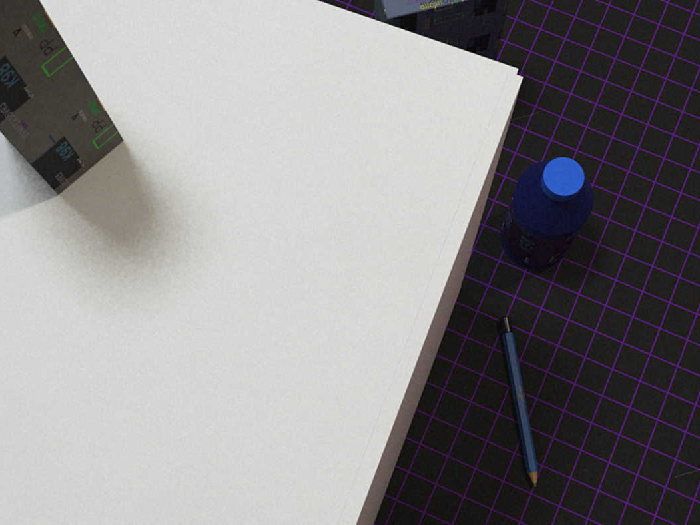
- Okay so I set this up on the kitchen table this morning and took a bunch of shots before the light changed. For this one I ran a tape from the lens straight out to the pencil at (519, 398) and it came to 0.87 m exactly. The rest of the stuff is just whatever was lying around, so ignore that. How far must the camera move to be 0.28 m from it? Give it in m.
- 0.59 m
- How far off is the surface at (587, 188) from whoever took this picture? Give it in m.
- 0.809 m
